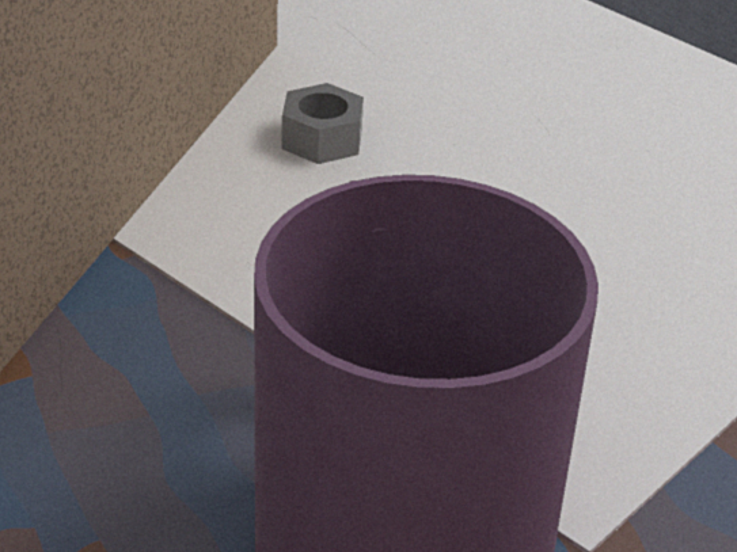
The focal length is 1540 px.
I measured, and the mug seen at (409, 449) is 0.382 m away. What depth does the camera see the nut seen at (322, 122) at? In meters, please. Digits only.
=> 0.623
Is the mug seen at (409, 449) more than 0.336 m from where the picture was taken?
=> yes
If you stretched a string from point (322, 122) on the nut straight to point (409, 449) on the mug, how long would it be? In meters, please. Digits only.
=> 0.265
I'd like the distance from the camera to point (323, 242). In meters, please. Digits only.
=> 0.439
